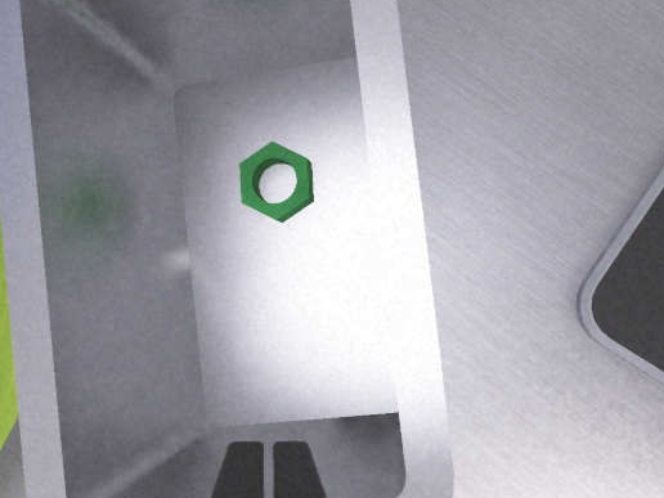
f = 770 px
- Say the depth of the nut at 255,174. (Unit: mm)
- ~180 mm.
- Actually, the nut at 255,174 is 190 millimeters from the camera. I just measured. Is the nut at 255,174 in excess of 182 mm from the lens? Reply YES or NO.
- YES.
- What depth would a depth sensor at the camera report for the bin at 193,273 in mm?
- ~197 mm.
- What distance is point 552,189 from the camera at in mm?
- ~192 mm.
